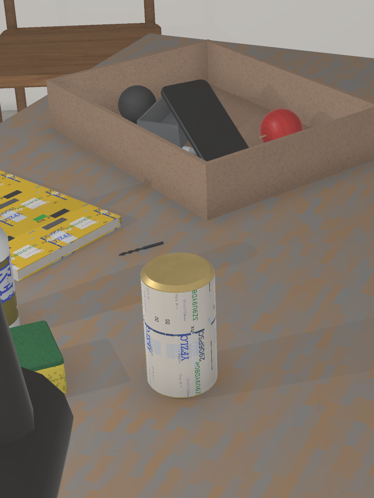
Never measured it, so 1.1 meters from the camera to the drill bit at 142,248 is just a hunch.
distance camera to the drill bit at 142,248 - 1.158 meters
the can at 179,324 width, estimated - 0.064 meters
